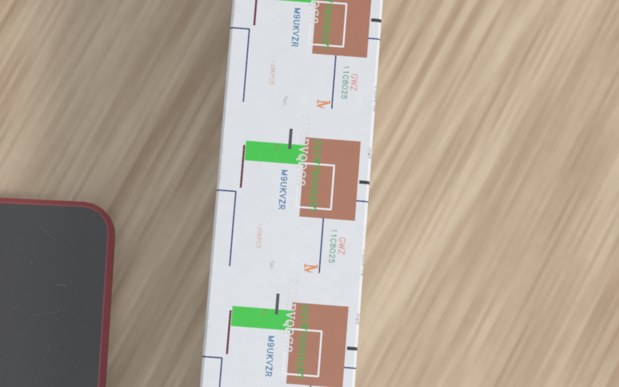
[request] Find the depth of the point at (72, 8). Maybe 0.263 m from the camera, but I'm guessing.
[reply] 0.579 m
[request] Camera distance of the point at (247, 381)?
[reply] 0.52 m
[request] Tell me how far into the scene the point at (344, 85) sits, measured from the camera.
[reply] 0.532 m
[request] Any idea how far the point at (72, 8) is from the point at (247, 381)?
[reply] 0.147 m
